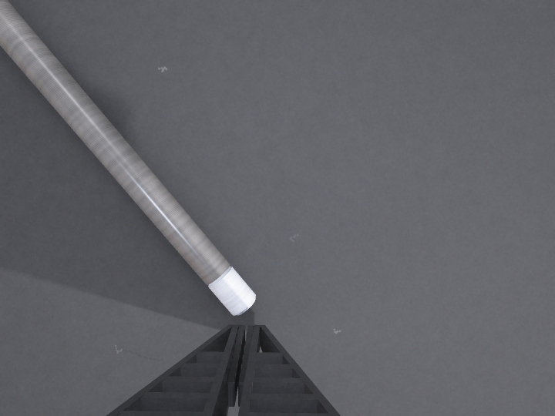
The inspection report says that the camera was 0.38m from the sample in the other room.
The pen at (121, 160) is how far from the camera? The distance from the camera to the pen at (121, 160) is 0.125m.
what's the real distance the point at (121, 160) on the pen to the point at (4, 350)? Measured point to point, the point at (121, 160) on the pen and the point at (4, 350) are 0.09m apart.
